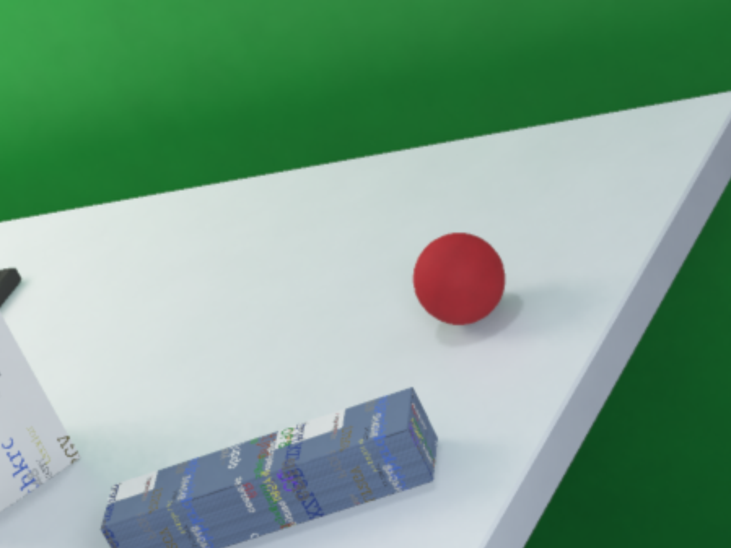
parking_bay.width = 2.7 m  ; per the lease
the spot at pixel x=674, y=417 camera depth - 2.27 m
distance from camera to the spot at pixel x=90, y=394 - 1.96 m
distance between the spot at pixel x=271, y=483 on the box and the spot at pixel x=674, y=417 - 0.65 m
